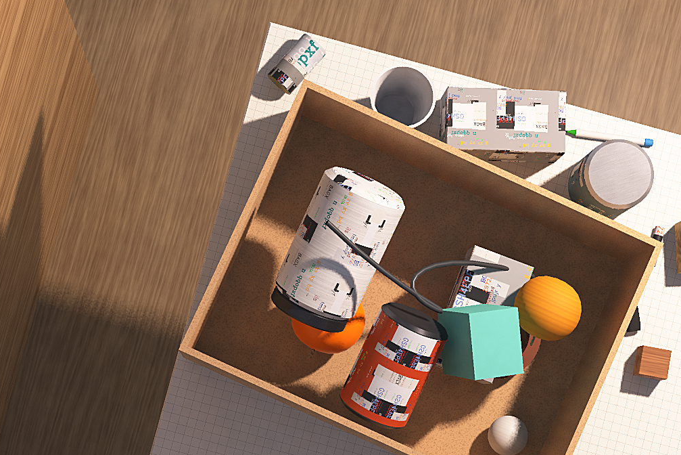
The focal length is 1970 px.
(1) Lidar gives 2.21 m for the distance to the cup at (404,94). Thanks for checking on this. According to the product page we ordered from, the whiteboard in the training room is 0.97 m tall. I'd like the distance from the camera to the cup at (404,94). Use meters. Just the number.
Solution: 2.21
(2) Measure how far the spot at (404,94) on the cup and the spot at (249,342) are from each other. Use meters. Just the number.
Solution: 0.33
